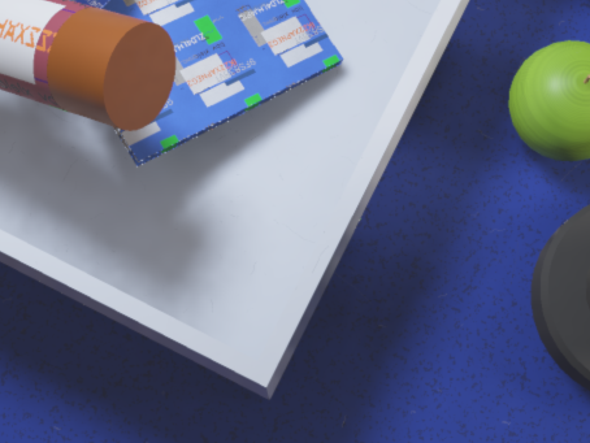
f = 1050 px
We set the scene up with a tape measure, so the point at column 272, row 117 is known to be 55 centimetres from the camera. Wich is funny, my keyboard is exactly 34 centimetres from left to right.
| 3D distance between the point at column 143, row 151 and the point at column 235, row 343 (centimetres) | 10.6 |
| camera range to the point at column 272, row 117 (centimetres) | 55 |
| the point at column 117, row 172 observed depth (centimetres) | 54.3 |
